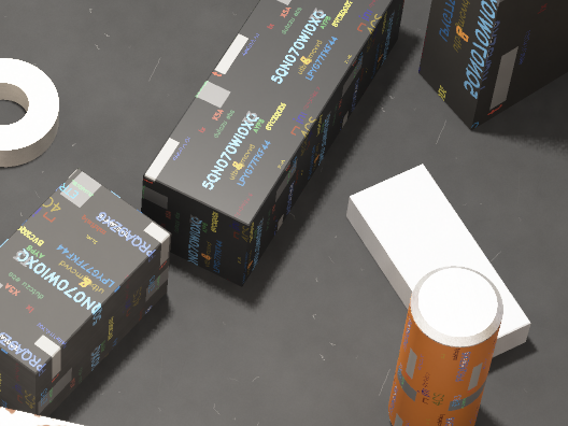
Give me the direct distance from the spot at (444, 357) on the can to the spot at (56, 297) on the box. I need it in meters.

~0.23 meters

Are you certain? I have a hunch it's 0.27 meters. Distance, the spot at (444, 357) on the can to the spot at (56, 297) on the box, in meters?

~0.23 meters

